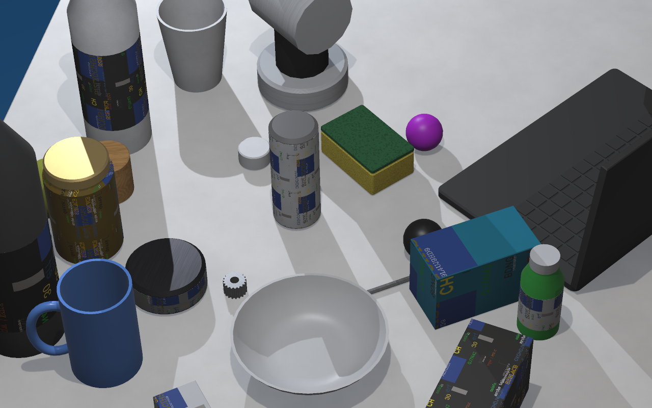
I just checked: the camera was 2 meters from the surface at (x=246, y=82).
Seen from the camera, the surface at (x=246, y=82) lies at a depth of 2 meters.
